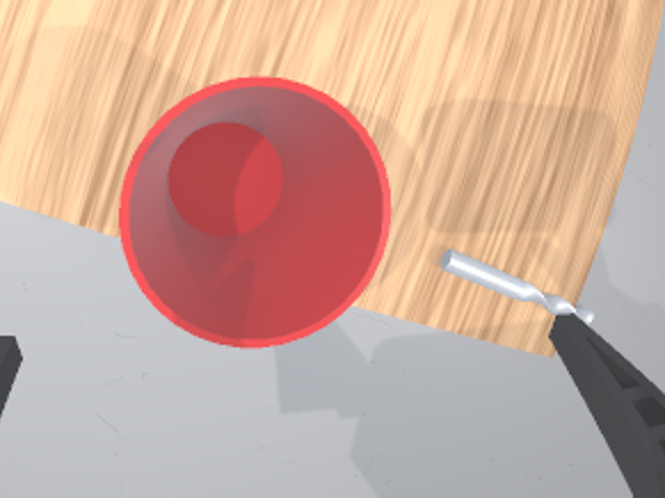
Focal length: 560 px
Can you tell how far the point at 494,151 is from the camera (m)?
0.306 m

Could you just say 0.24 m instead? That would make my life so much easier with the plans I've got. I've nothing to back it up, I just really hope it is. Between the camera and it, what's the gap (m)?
0.306 m

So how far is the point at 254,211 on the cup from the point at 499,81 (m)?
0.155 m

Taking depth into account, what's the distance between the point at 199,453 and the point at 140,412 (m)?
0.043 m

